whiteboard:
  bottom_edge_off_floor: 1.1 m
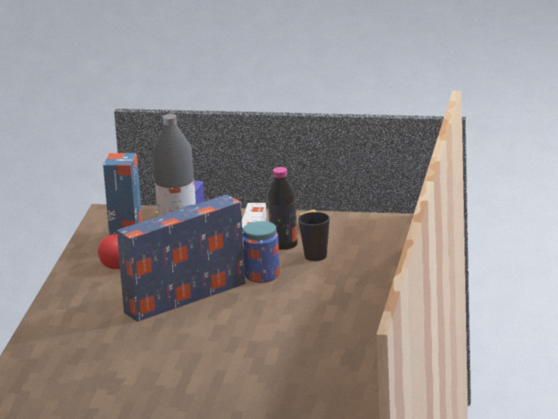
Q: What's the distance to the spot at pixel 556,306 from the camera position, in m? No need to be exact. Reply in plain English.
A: The camera is separated from the spot at pixel 556,306 by 6.5 m.
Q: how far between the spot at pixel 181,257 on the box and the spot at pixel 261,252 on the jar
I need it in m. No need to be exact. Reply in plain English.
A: A string stretched from the spot at pixel 181,257 on the box to the spot at pixel 261,252 on the jar would measure 0.2 m.
